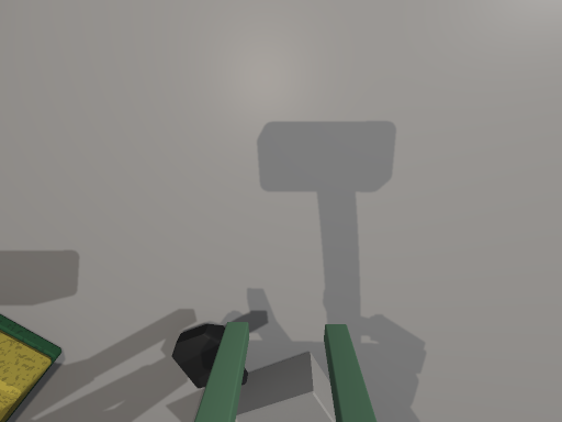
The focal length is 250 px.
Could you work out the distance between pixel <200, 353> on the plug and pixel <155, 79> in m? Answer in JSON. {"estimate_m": 0.13}
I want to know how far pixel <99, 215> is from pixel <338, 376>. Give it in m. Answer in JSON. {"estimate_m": 0.12}
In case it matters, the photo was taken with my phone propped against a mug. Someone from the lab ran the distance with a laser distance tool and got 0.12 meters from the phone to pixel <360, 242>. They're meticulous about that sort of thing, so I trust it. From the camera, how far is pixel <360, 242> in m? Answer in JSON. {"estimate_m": 0.12}
